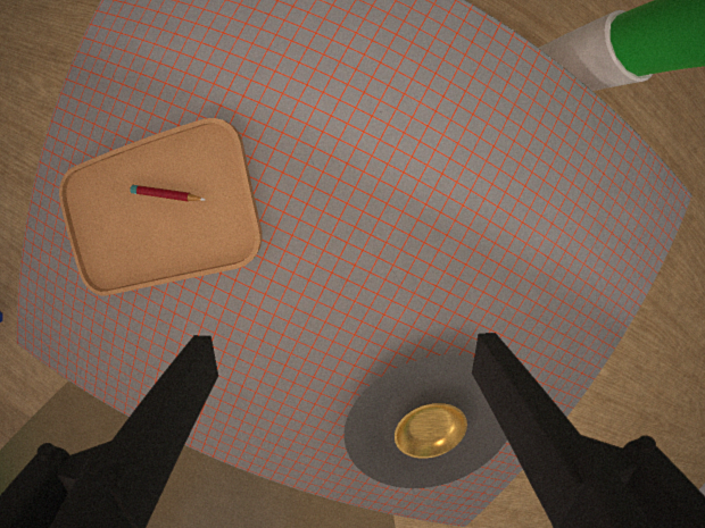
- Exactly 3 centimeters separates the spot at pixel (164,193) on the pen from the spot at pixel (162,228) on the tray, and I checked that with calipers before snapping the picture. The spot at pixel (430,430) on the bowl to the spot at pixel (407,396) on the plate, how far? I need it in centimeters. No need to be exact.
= 5
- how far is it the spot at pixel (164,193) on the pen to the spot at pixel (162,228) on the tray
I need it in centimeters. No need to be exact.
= 3
